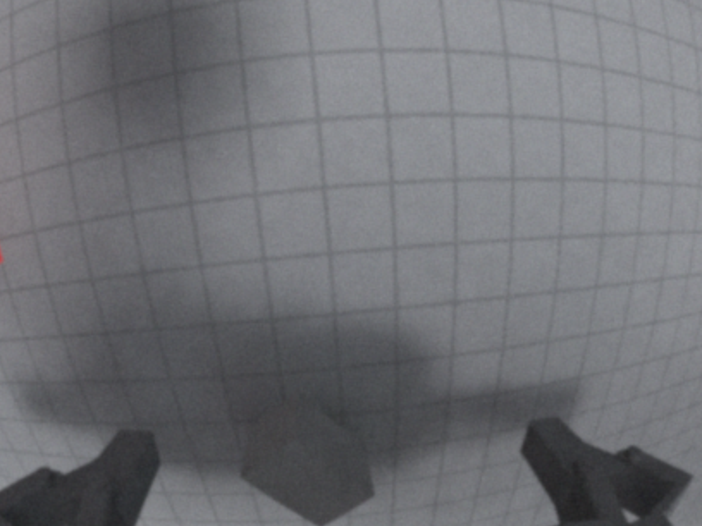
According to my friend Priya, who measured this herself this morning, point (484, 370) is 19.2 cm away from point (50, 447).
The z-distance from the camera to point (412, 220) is 12.7 cm.
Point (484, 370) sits 14.6 cm from the camera.
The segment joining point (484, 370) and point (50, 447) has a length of 19.2 cm.
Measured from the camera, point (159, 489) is 14.8 cm away.
